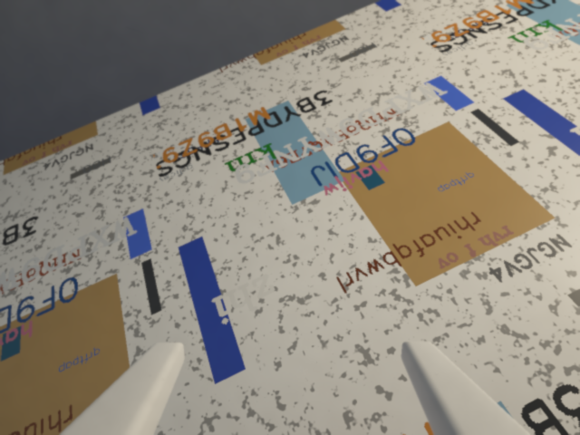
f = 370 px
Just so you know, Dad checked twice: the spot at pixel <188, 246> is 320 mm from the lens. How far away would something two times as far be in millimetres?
That comes to 640 mm.
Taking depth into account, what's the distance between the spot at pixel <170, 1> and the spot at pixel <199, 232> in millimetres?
I get 422 mm.
